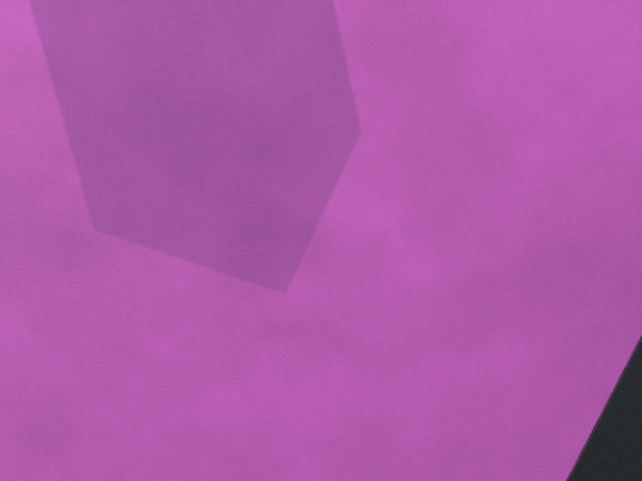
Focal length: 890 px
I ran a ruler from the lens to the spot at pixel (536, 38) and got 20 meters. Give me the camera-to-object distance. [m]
That 20 meters doesn't fit this picture. I'd estimate 0.198 meters.

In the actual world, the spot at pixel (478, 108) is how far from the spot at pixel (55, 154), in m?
roughly 0.104 meters

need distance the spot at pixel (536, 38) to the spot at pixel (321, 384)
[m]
Just about 0.116 meters.

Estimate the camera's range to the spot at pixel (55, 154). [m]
I'd estimate 0.22 meters.

